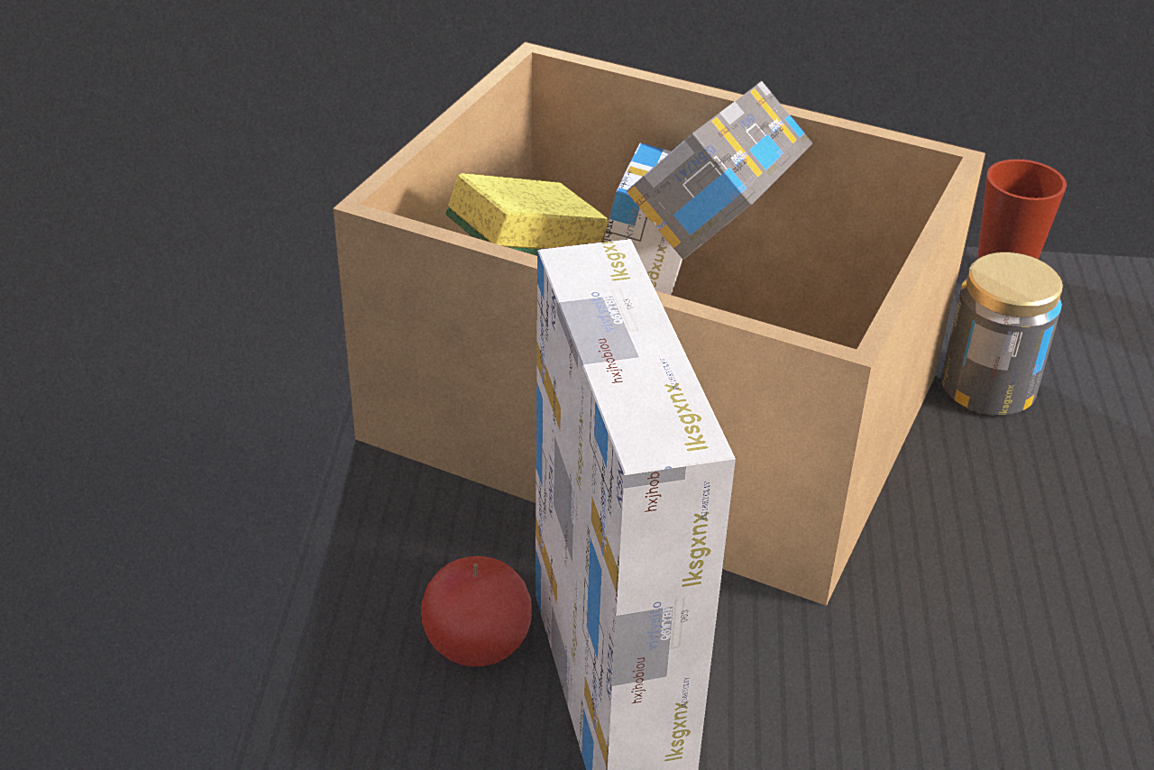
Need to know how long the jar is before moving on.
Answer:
134 millimetres
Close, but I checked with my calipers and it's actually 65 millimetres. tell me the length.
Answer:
65 millimetres
